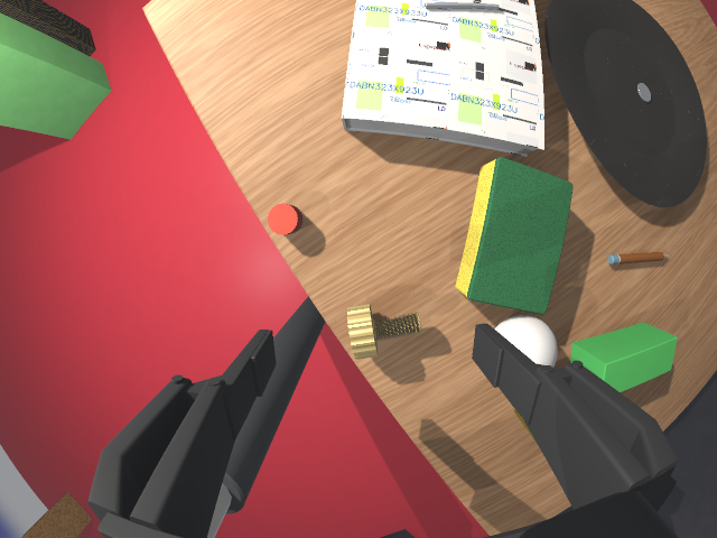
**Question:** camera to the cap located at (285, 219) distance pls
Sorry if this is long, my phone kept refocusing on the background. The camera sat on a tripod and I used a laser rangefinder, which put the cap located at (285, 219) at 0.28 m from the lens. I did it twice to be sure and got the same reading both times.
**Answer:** 0.28 m.

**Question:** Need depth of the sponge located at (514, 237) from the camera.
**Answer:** About 0.25 m.

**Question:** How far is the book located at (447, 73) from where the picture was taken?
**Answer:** About 0.241 m.

